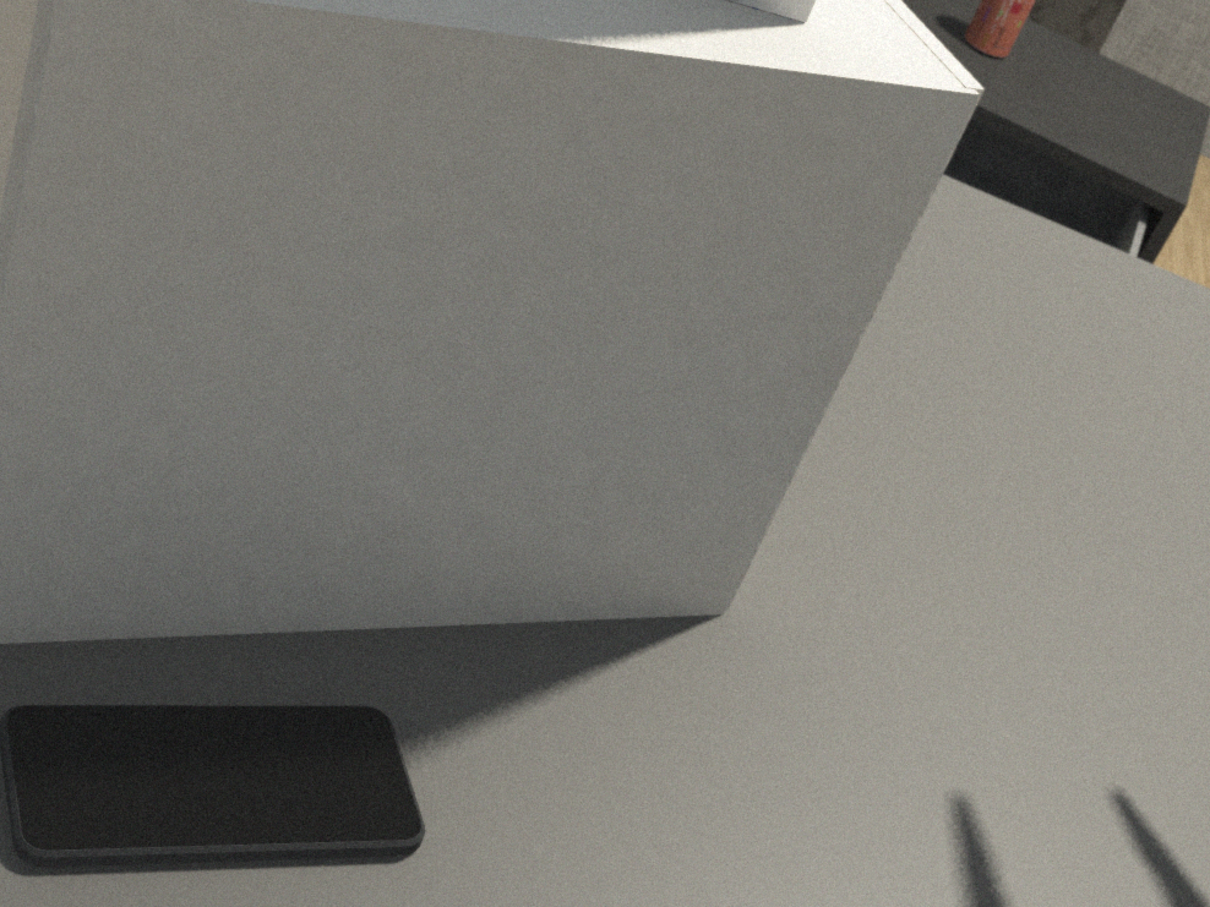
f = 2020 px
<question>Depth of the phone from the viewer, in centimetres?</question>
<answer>71.5</answer>
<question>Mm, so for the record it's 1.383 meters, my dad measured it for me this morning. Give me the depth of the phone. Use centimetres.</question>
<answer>138.3</answer>
